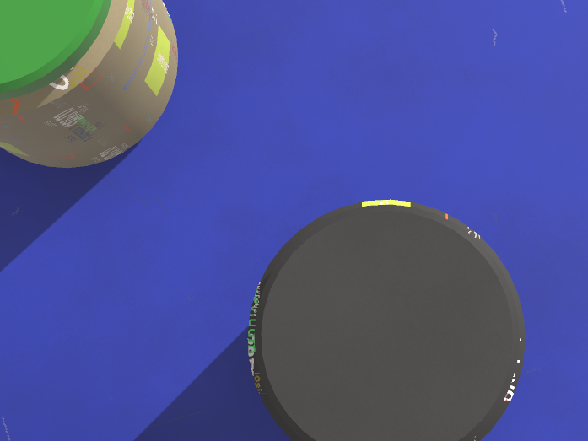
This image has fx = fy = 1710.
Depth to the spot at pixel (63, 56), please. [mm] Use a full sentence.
The spot at pixel (63, 56) sits 478 mm from the camera.
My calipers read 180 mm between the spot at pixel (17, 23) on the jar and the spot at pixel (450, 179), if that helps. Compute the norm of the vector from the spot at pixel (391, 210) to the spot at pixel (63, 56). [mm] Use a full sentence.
Measured in 3D, the distance from the spot at pixel (391, 210) to the spot at pixel (63, 56) is 92 mm.
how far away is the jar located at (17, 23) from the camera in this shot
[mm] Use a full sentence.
Measured from the camera, the jar located at (17, 23) is 435 mm away.
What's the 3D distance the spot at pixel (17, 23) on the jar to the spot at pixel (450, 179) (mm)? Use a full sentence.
The segment joining the spot at pixel (17, 23) on the jar and the spot at pixel (450, 179) has a length of 180 mm.
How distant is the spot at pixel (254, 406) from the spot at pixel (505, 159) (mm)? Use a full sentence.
The segment joining the spot at pixel (505, 159) and the spot at pixel (254, 406) has a length of 116 mm.
